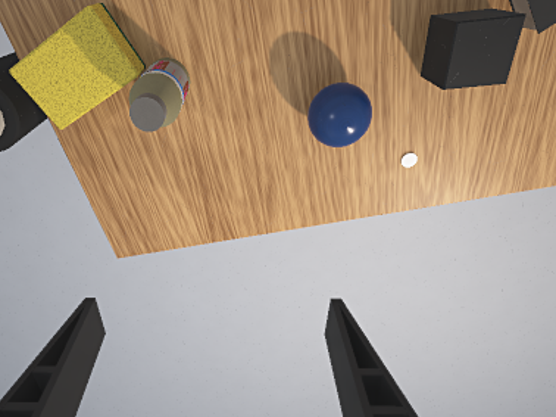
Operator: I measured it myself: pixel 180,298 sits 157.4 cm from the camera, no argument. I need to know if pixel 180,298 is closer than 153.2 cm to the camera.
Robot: No.
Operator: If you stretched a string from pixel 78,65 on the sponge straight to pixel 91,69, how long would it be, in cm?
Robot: 1.4 cm.
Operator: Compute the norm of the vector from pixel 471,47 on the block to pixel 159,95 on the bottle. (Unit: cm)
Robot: 29.9 cm.
